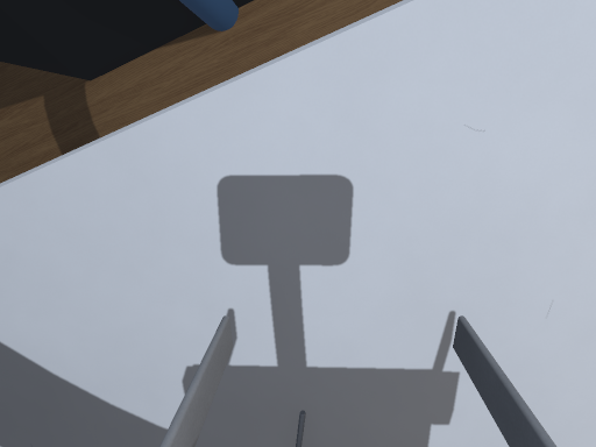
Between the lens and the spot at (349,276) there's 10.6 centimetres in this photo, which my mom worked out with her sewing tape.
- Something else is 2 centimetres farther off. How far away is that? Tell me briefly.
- That comes to 12.6 centimetres.
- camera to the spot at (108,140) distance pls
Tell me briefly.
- The camera is 10.2 centimetres from the spot at (108,140).
